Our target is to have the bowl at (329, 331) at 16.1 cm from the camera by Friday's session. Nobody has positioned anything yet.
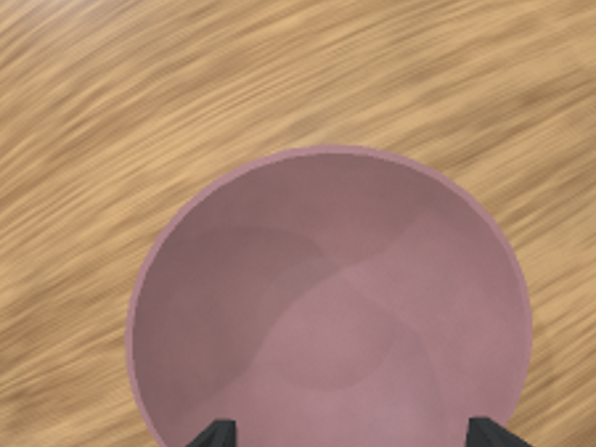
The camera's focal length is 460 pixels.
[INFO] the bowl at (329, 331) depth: 21.4 cm
